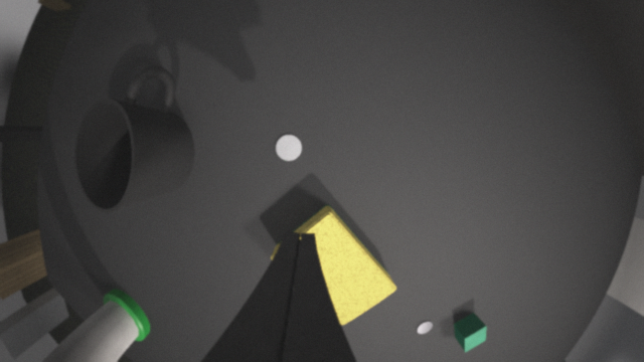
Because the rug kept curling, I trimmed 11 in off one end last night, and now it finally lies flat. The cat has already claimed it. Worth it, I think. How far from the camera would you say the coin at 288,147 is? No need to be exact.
Around 8 in.
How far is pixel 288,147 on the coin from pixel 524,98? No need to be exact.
Around 12 in.
